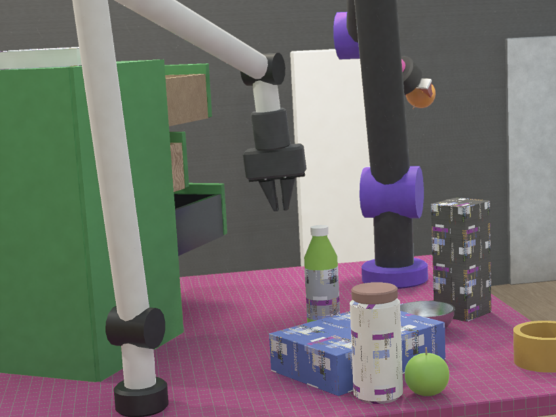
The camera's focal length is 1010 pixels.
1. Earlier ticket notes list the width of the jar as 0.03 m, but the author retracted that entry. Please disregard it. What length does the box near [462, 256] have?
Approximately 0.21 m
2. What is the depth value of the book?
Approximately 1.47 m
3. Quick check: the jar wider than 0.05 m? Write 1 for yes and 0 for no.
1
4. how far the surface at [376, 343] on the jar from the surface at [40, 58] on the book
Approximately 0.64 m
